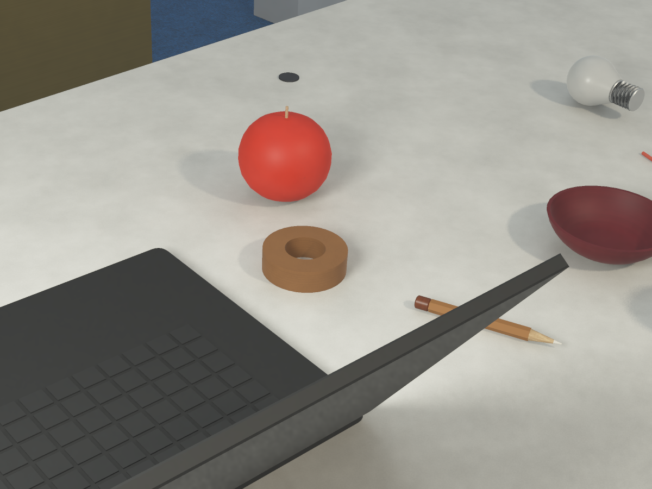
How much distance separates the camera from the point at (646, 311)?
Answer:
The point at (646, 311) is at a depth of 811 millimeters.
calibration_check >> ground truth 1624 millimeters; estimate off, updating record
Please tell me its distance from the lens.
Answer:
The point at (646, 311) sits 1624 millimeters from the camera.
